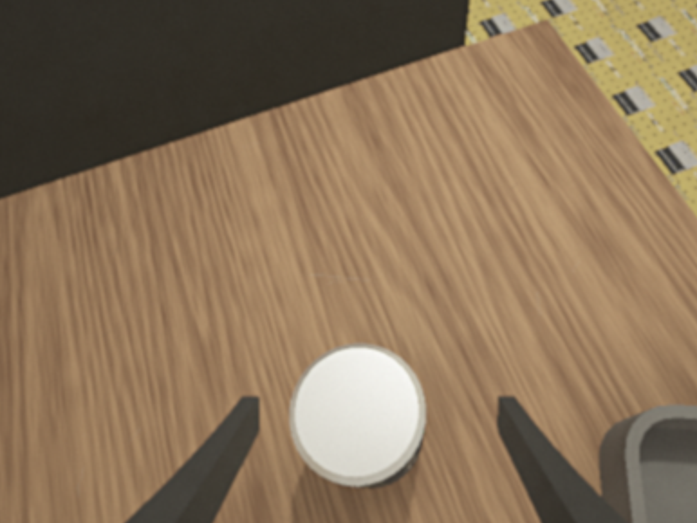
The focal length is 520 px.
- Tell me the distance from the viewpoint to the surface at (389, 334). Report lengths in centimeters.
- around 40.6cm
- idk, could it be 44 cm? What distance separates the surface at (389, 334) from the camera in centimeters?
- around 40.6cm
